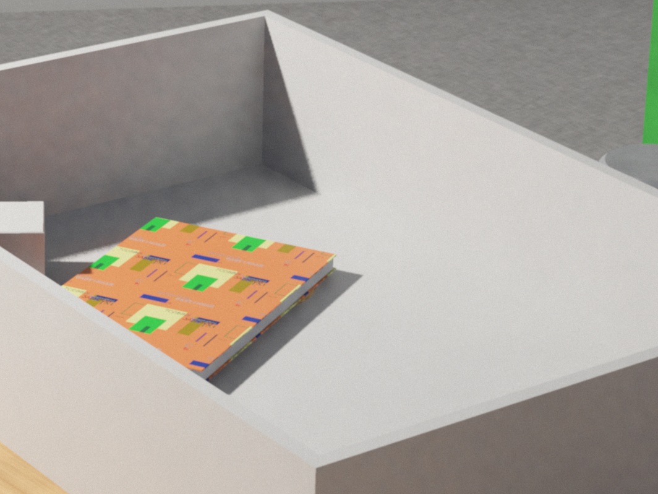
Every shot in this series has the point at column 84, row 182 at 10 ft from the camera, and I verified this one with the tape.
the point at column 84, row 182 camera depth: 10 ft
